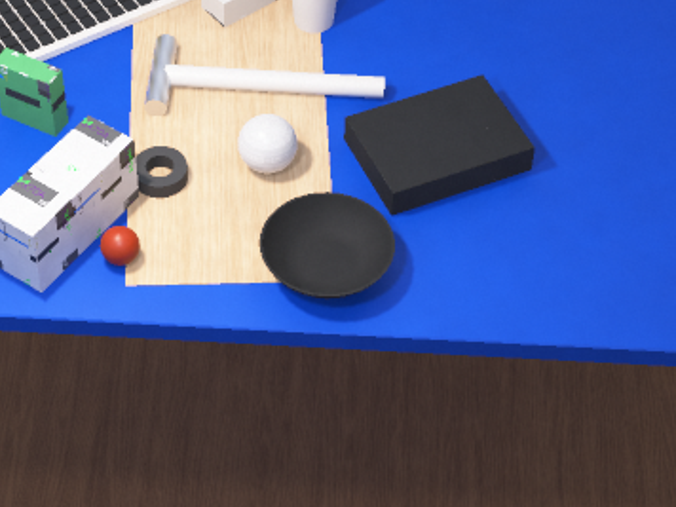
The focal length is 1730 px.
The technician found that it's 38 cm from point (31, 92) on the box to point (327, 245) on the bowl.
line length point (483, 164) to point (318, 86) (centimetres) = 23
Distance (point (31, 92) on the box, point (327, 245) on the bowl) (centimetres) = 38
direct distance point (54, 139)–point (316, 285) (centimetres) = 37
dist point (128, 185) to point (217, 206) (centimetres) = 10
